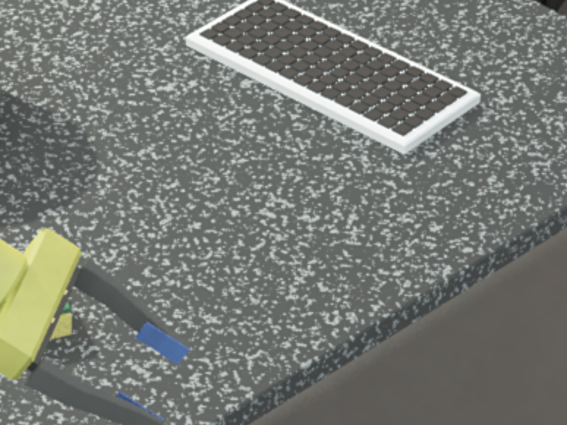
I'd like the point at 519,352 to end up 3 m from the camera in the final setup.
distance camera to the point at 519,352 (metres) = 3.05
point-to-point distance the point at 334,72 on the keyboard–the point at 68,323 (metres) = 0.5
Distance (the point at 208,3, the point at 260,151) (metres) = 0.29
